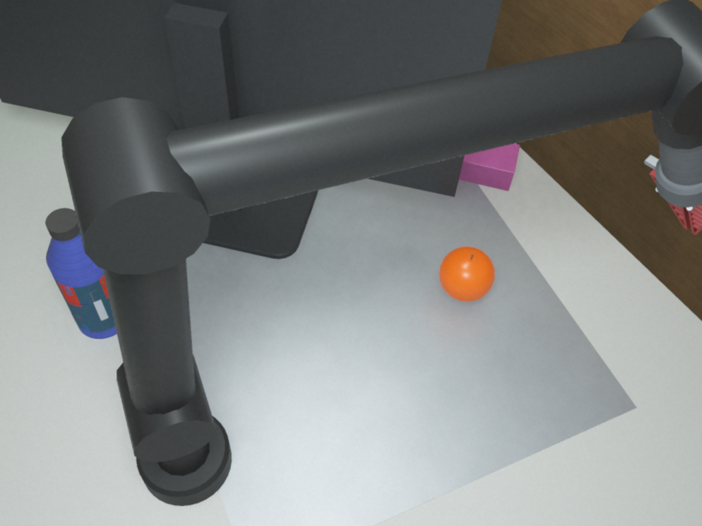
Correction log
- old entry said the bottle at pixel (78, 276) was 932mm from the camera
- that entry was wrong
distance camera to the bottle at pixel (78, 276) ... 725mm
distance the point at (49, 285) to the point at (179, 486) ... 309mm
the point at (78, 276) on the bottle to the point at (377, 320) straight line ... 326mm
